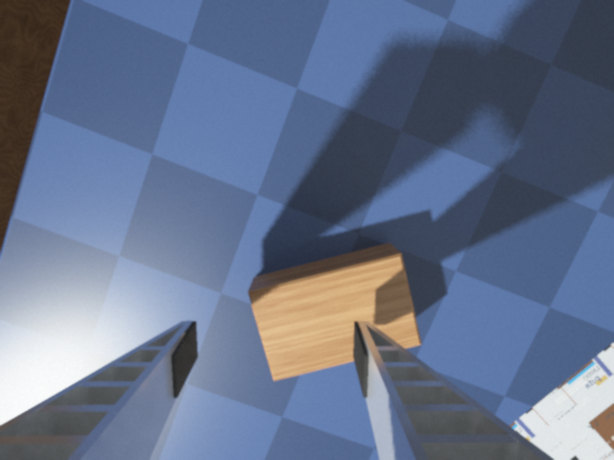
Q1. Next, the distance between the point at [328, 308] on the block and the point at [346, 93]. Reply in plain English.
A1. It's about 96 mm.

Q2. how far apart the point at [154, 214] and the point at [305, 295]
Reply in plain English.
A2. Around 82 mm.

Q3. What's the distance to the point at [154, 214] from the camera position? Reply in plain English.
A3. Estimated at 193 mm.

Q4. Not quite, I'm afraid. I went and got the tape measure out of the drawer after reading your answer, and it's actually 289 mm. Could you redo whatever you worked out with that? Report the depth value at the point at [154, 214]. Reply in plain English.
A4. The answer is 289 mm.

